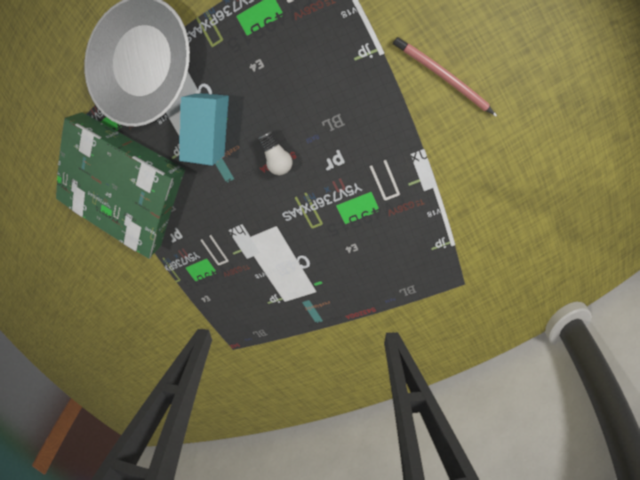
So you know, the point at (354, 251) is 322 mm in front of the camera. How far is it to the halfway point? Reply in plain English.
That would be 161 mm.
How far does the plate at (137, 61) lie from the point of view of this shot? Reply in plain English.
Along the camera's viewing axis, the plate at (137, 61) is 237 mm out.
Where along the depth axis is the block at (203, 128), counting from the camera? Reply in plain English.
The block at (203, 128) has a depth from the camera of 244 mm.
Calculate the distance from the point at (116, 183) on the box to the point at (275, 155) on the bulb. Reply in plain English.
Taking depth into account, the point at (116, 183) on the box and the point at (275, 155) on the bulb are 167 mm apart.
